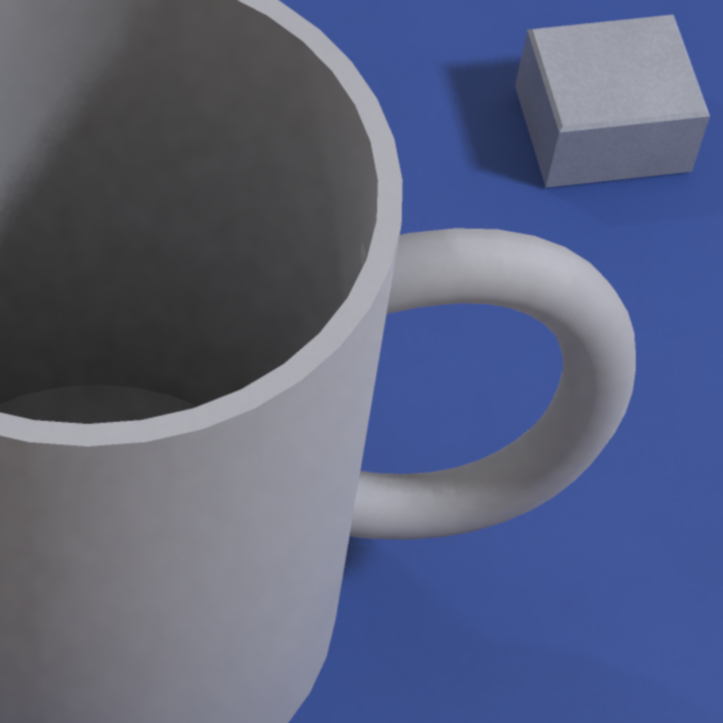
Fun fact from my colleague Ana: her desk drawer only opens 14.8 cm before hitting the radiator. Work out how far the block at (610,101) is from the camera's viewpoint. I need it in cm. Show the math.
True size ≈ 3.1 cm
Opposite edges: (523, 110), (700, 90)
Size in pixels = √((700 − 523)² + (110 − 90)²) = 178 px
Focal length ≈ 2350 px
Distance = focal length × true size ÷ size in pixels = 2350 × 3.1 ÷ 178 = 40.9 cm
